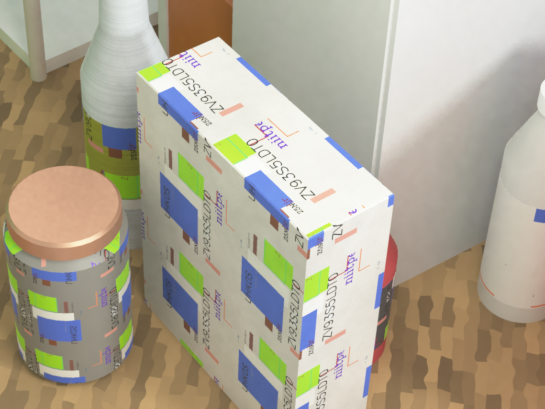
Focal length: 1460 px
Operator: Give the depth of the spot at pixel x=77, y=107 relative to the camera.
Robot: 1138 mm.
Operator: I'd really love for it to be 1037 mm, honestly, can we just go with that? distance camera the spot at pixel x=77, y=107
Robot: 1138 mm.
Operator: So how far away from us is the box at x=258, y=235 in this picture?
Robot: 810 mm.
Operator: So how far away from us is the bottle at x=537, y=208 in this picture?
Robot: 921 mm.
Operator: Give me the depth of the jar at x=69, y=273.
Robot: 867 mm.
